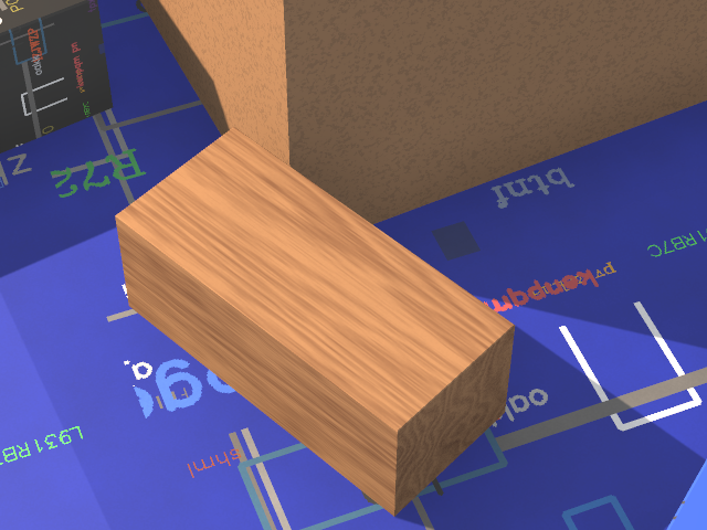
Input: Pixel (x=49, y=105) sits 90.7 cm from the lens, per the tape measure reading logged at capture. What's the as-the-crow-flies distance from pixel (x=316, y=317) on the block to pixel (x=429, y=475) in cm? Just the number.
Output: 8.6
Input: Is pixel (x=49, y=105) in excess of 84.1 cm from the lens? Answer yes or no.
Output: Yes.
